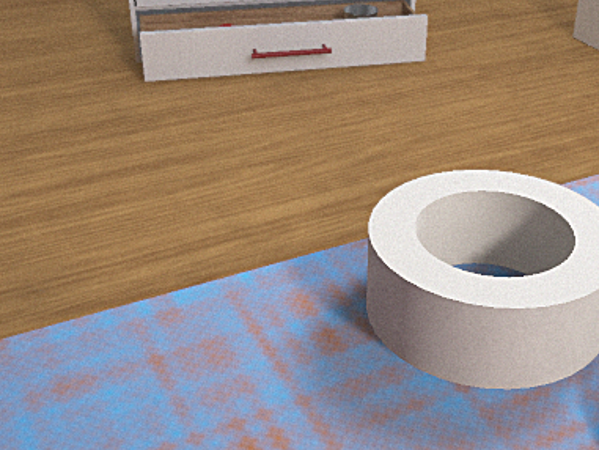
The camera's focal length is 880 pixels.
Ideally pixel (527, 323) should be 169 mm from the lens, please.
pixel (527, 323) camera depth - 156 mm.
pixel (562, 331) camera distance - 158 mm.
